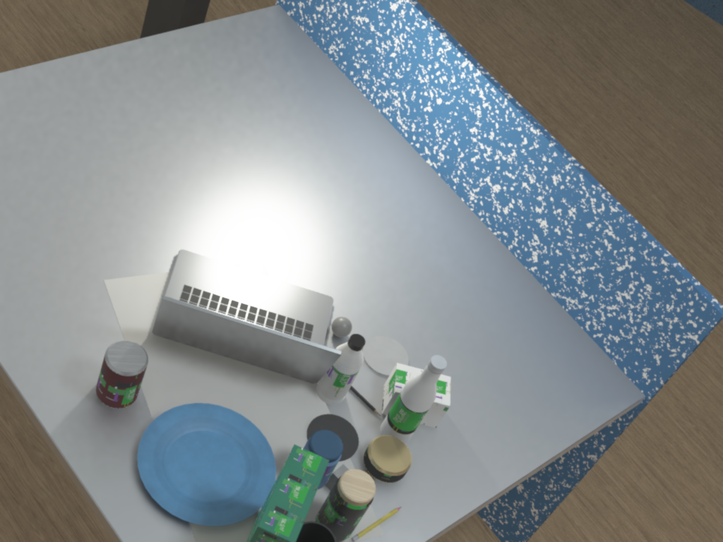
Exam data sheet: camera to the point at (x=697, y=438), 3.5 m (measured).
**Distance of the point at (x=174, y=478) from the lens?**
2.03 m

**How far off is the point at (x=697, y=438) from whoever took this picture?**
3.5 m

